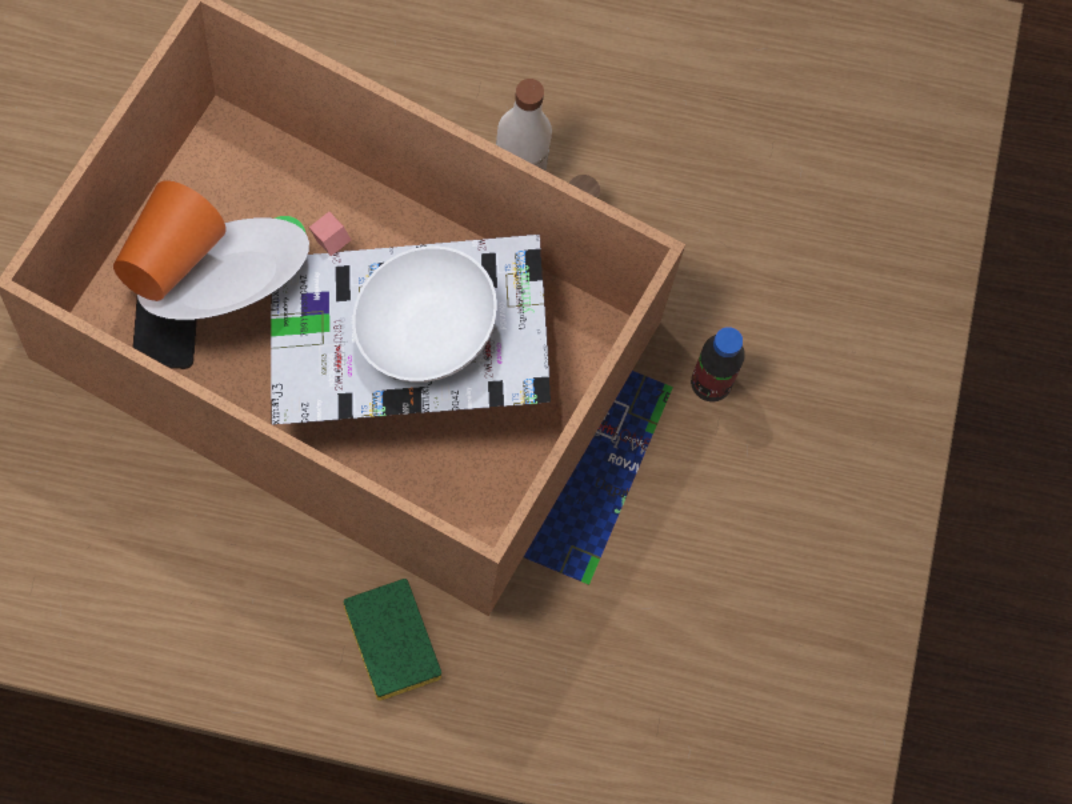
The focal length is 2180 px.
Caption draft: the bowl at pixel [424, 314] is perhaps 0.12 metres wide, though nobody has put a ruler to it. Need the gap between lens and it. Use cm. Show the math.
Real span ≈ 15.1 cm
Endpoints: (354, 314), (495, 314)
Apparent span = 495 - 354 = 141 px
Distance = focal length · real span / apparent span = 2180 · 15.1 / 141 = 233.5 cm
